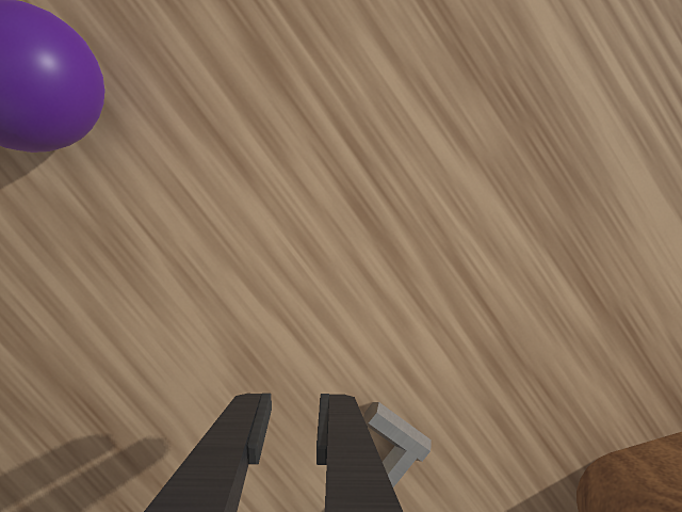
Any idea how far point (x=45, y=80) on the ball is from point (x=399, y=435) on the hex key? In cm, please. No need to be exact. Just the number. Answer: 13
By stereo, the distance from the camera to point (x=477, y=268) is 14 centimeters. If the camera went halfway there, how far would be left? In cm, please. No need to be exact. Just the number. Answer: 7
